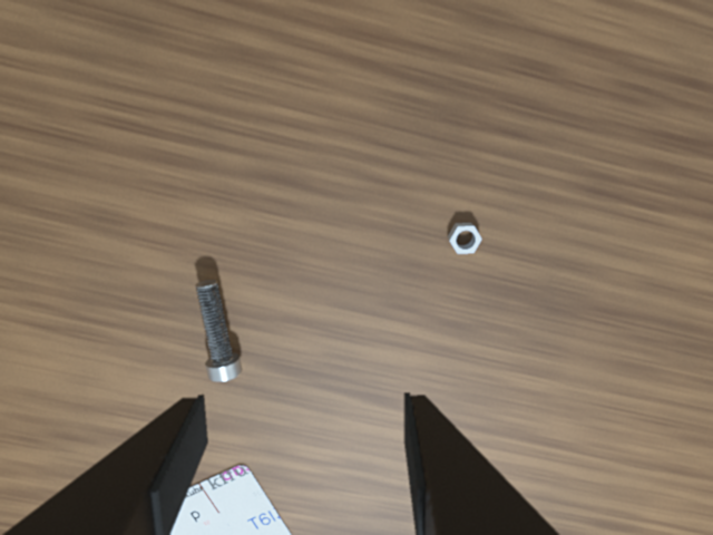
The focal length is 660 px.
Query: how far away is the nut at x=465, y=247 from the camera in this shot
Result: around 232 mm
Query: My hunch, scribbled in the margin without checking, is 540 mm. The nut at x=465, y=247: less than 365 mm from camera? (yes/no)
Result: yes
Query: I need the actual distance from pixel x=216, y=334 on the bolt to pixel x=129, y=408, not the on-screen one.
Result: around 50 mm
